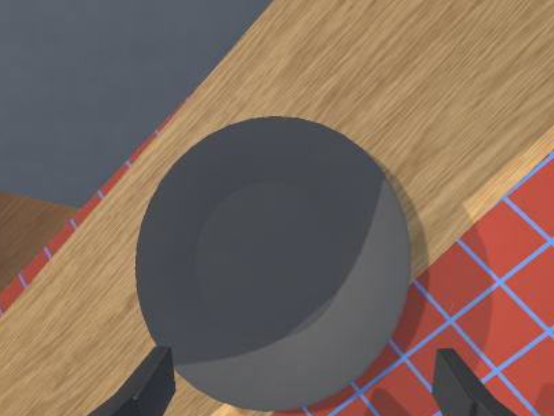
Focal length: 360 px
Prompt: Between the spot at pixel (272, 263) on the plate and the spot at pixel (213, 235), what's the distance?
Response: about 57 millimeters

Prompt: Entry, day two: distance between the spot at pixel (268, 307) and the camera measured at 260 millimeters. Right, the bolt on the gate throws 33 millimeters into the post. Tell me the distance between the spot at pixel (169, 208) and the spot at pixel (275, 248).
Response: about 94 millimeters

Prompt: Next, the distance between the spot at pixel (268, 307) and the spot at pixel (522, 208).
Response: about 185 millimeters

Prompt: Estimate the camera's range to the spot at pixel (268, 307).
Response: 260 millimeters

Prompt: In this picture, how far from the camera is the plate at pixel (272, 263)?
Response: about 266 millimeters

